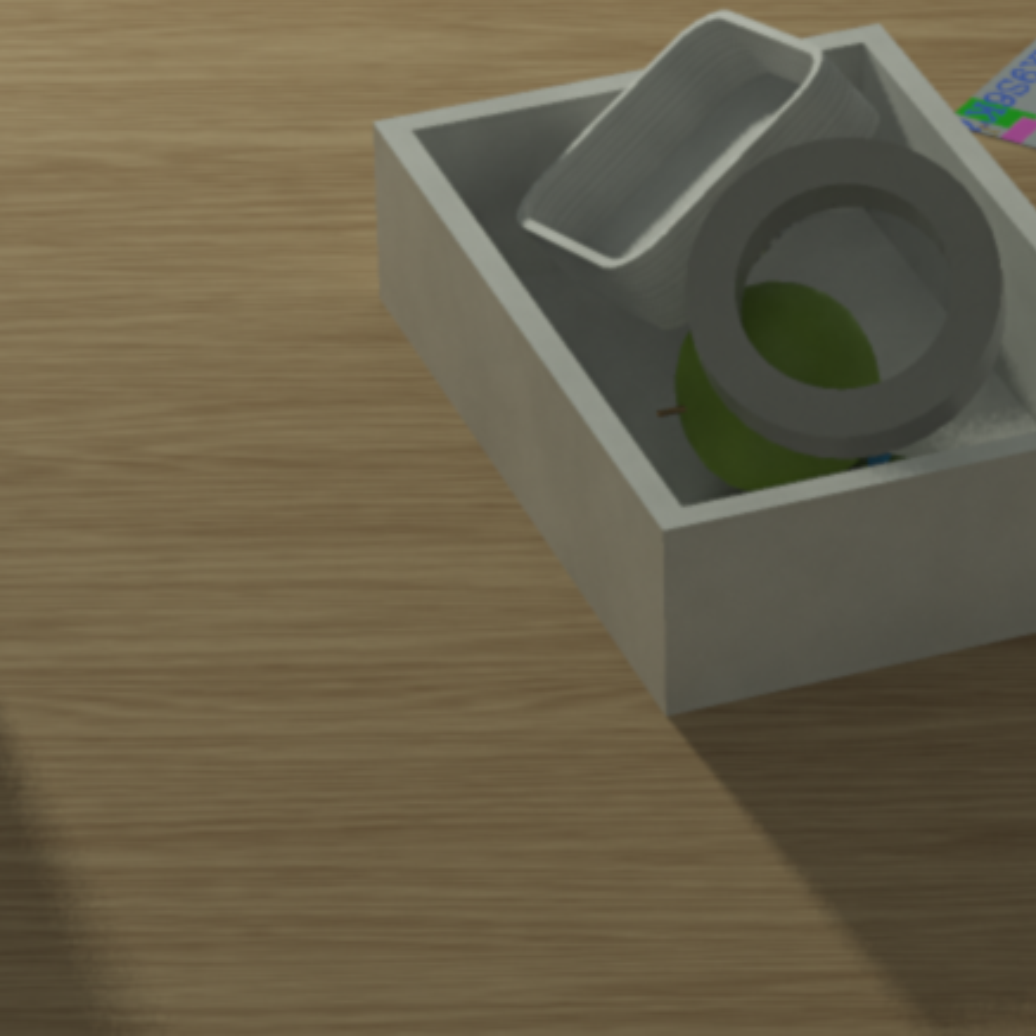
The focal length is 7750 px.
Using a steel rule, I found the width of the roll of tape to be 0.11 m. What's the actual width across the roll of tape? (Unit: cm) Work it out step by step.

Real size = 11.0 cm (as stated)
Answer: 11.0 cm
